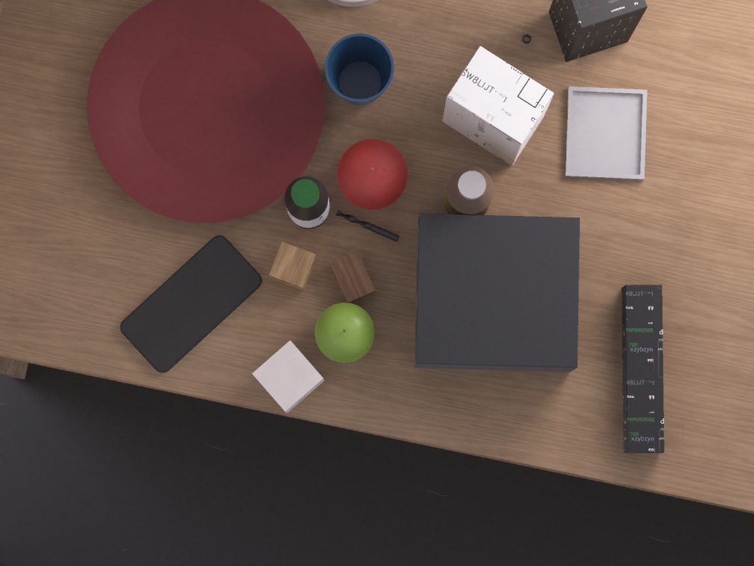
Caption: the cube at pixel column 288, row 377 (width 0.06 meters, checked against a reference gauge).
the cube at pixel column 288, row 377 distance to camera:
2.85 meters
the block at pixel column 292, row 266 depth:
2.88 meters
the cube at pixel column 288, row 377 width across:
0.06 meters
